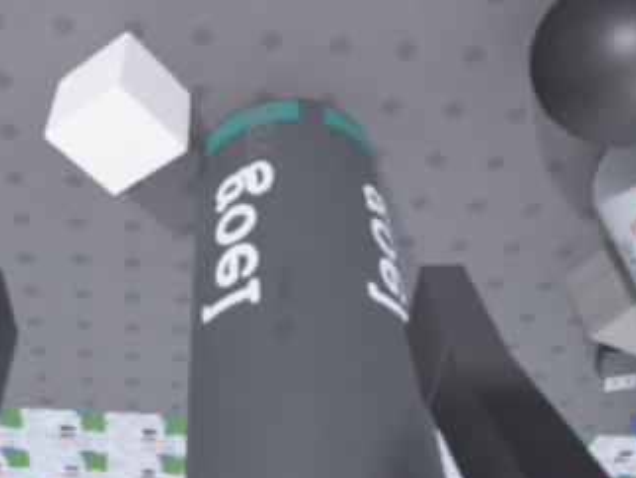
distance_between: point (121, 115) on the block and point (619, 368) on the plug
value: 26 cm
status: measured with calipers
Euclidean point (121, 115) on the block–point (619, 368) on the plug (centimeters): 26
